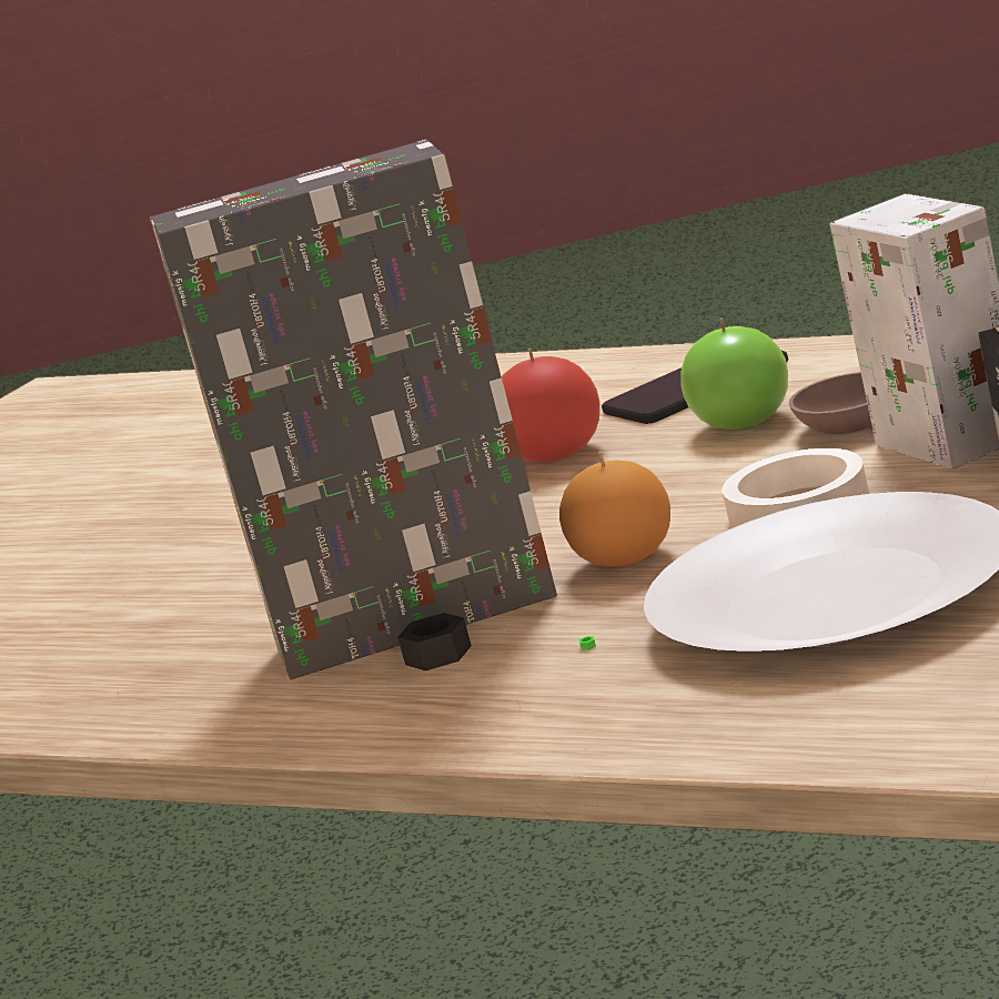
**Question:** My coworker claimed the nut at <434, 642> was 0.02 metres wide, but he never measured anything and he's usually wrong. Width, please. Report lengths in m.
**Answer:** About 0.04 metres.

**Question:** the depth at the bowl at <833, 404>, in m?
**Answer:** About 2.07 metres.

